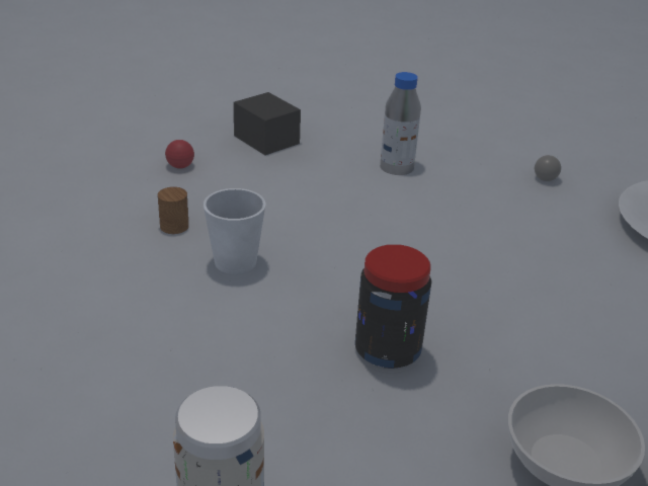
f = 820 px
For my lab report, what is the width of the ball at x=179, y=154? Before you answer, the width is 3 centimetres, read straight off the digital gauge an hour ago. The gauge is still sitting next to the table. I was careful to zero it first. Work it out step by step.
True span = 3.0 cm (given)
Answer: 3.0 cm
